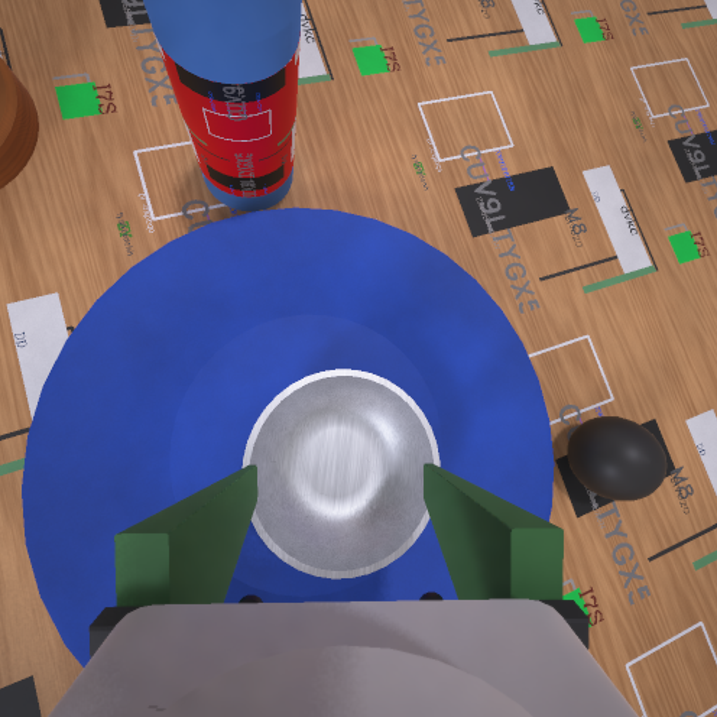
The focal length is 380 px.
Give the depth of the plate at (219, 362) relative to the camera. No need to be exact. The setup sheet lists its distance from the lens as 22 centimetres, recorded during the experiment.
The camera is 22 centimetres from the plate at (219, 362).

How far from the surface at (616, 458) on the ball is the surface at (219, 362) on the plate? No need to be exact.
I get 23 centimetres.

